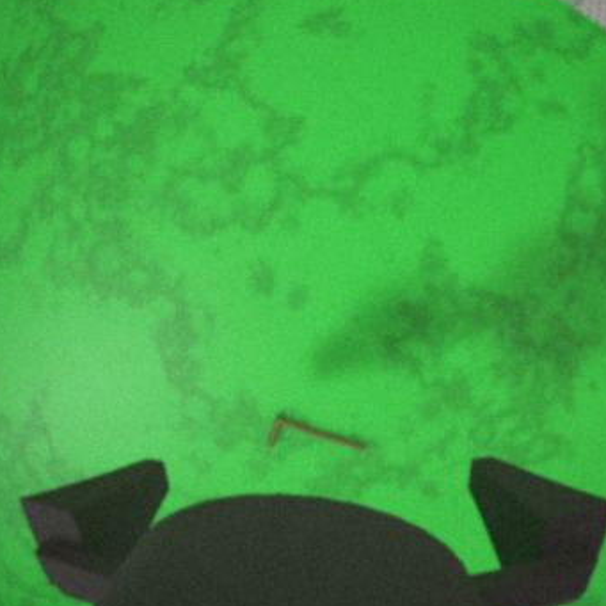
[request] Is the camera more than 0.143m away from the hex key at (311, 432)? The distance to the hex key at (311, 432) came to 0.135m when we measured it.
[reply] No.
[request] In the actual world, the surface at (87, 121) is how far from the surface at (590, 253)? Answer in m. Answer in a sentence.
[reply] It comes to 0.214m.
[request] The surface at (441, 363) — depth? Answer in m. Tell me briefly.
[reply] Depth: 0.13m.
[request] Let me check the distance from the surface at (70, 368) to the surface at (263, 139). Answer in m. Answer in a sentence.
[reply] I get 0.124m.
